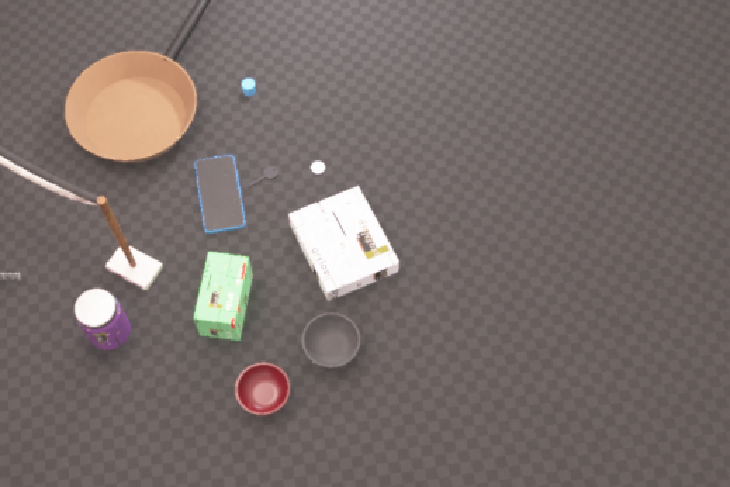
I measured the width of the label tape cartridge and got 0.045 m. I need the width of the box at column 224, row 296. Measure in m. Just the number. 0.07
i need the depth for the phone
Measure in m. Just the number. 1.59
